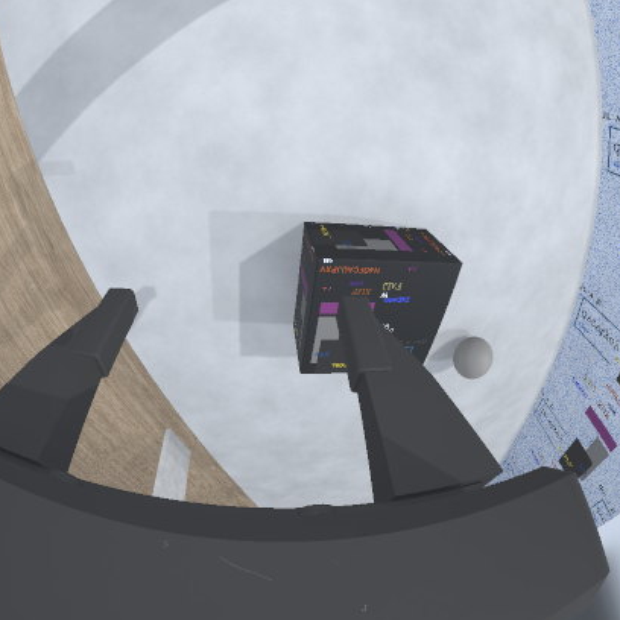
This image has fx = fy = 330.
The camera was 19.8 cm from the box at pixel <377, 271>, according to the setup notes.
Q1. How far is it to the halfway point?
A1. 9.9 cm

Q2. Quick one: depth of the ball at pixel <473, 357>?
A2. 30.8 cm

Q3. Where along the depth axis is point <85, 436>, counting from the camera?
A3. 176.2 cm

